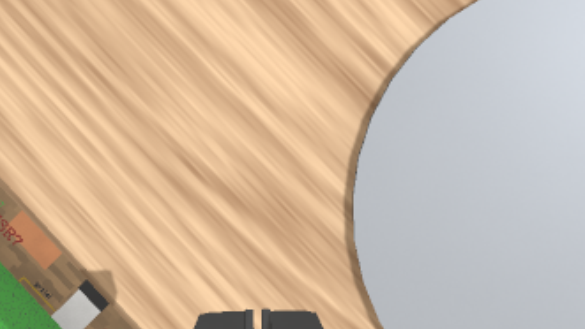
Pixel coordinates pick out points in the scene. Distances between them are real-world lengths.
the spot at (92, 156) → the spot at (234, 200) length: 3.2 centimeters.
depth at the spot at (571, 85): 19 centimeters.
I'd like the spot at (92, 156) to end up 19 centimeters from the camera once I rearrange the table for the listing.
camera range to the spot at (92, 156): 19.6 centimeters.
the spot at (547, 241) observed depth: 19.2 centimeters.
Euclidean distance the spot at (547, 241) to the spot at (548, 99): 2.9 centimeters.
